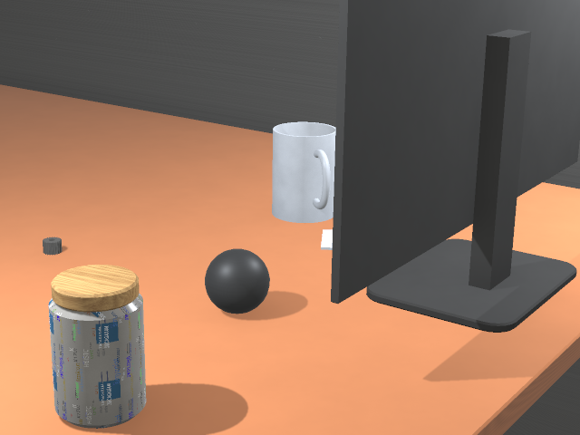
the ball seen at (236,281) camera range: 104.4cm
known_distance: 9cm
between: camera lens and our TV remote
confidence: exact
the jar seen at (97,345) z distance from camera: 82.6cm
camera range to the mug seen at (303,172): 134.3cm
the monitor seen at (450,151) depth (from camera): 104cm
